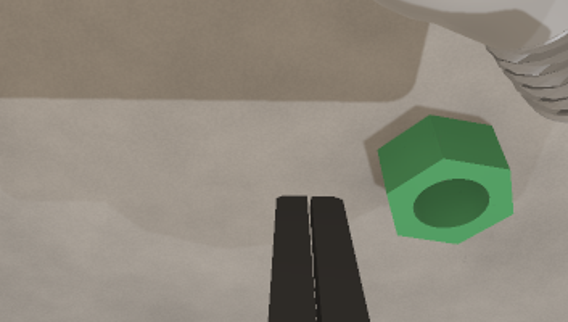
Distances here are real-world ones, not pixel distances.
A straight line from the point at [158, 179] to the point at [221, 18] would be 61 mm long.
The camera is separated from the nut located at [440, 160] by 172 mm.
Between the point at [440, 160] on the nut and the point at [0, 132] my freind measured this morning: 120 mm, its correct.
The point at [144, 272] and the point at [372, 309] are 85 mm apart.
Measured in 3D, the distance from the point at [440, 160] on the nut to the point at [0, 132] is 120 mm.
